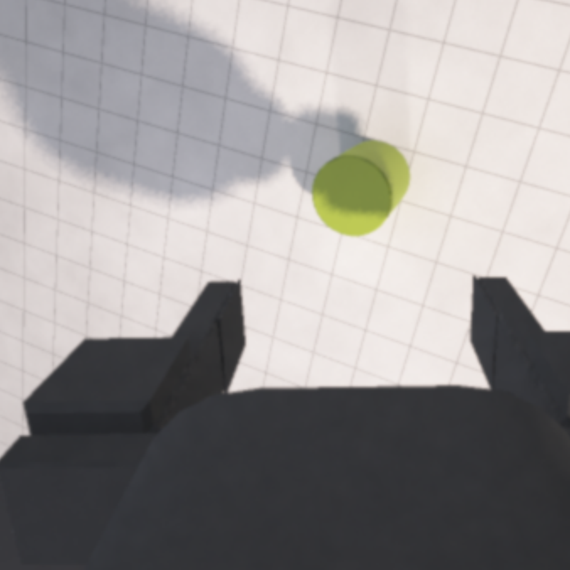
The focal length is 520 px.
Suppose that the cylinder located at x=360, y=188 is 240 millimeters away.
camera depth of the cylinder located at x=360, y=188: 240 millimeters.
